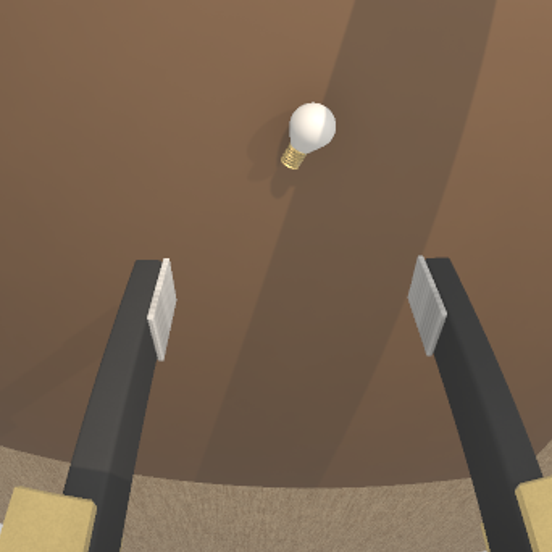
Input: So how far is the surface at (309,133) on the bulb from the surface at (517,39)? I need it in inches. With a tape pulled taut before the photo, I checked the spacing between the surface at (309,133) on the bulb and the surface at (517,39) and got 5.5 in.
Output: Measured point to point, the surface at (309,133) on the bulb and the surface at (517,39) are 5.5 in apart.
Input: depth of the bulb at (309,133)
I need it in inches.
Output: The camera sees the bulb at (309,133) at a depth of 9.1 in.
